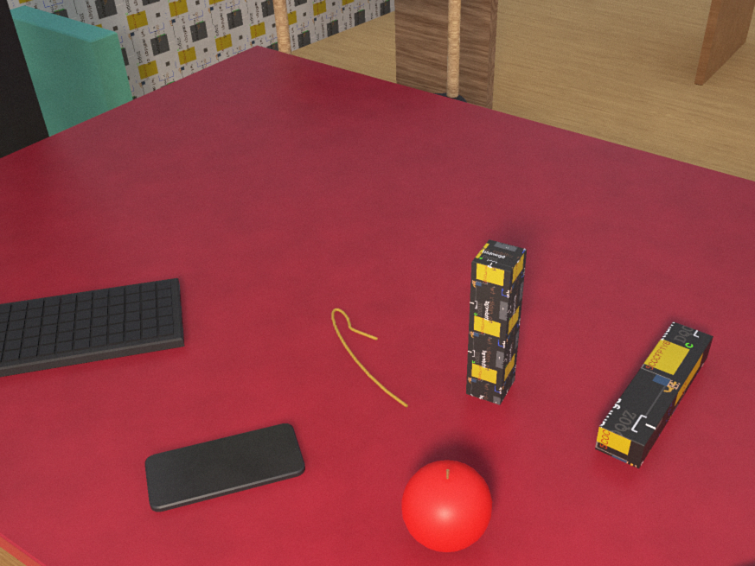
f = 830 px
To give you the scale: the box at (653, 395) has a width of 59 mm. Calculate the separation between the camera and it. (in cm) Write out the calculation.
Real span ≈ 5.9 cm (as stated)
Endpoints: (632, 379), (676, 406)
Apparent span = sqrt((676 - 632)^2 + (406 - 379)^2) = 52 px
Distance from the camera = focal length * real span / apparent span = 830 * 5.9 / 52 = 94.2 cm
